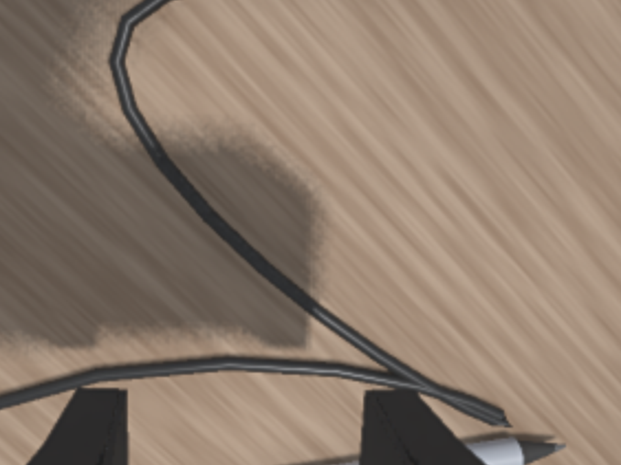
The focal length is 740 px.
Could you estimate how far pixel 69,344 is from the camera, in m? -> approximately 0.193 metres
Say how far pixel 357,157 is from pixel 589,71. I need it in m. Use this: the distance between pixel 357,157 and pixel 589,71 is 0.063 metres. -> 0.063 metres
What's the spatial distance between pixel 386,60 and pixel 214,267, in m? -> approximately 0.07 metres
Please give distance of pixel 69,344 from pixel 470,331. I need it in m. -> approximately 0.114 metres
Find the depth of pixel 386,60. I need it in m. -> approximately 0.198 metres
